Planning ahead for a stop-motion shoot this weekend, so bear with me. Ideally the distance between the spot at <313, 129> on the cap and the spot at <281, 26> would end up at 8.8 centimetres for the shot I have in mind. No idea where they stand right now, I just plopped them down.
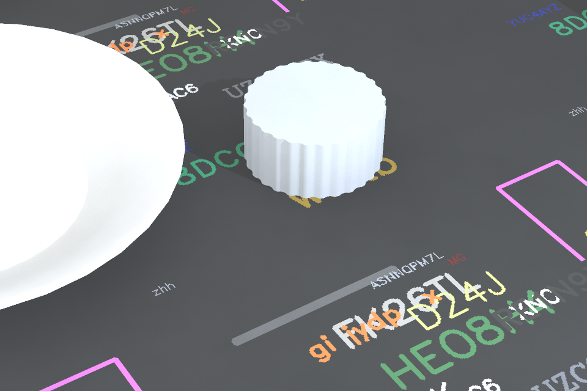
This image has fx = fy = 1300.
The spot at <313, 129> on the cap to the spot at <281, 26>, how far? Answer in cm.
~12 centimetres
